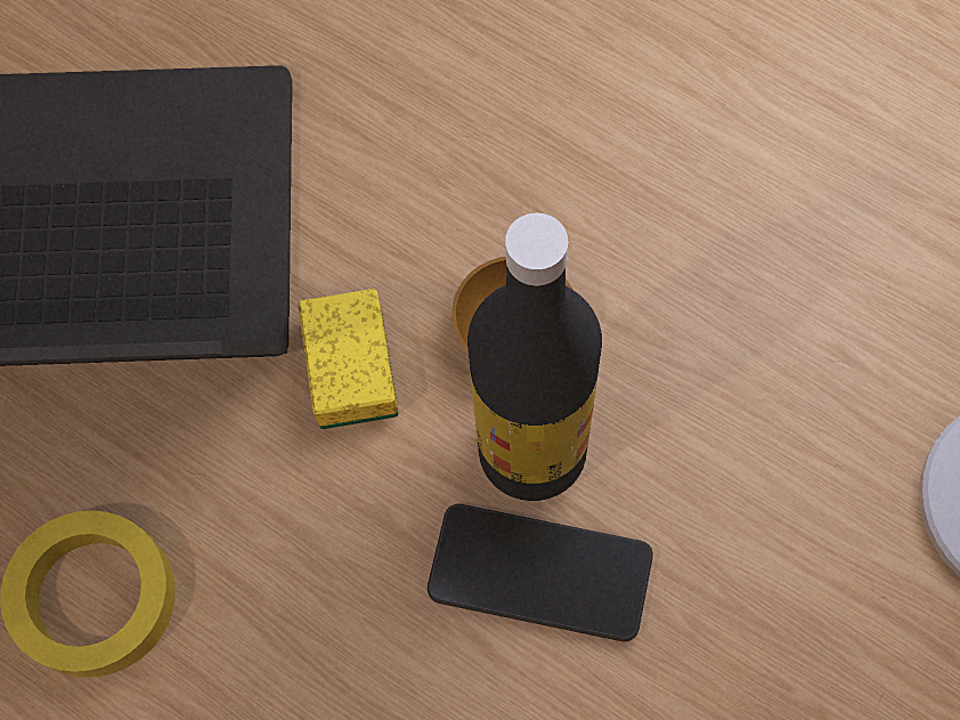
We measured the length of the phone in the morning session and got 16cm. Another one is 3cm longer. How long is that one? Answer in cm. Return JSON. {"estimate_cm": 19}
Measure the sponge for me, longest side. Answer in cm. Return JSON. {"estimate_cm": 10}
